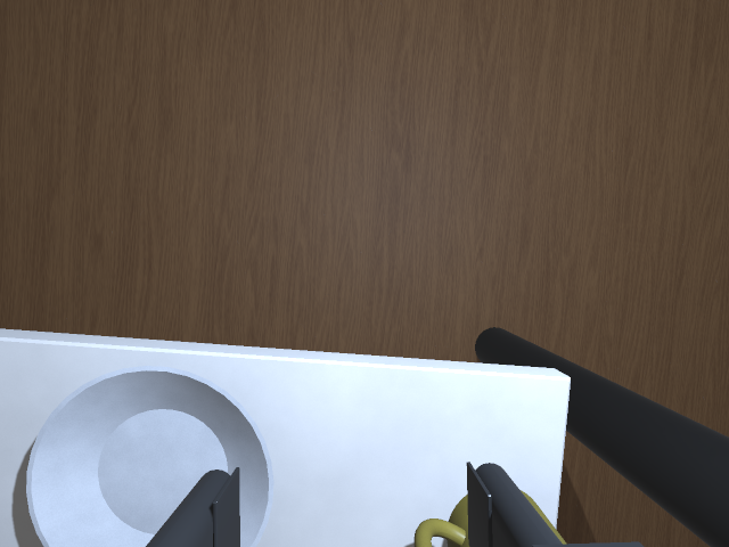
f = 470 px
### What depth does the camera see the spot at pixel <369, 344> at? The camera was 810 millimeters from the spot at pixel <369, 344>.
810 millimeters.

